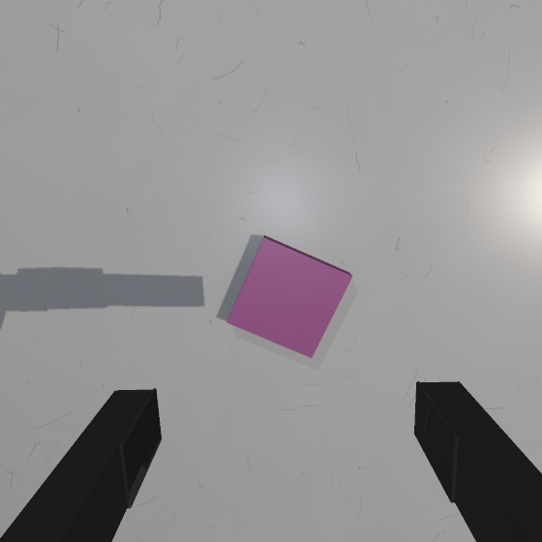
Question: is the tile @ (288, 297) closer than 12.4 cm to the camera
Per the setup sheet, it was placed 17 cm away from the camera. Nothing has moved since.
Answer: no

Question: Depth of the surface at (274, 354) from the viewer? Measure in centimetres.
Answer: 18.3

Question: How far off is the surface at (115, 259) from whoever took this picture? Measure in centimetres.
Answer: 17.6

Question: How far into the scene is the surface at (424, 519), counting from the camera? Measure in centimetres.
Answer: 20.1

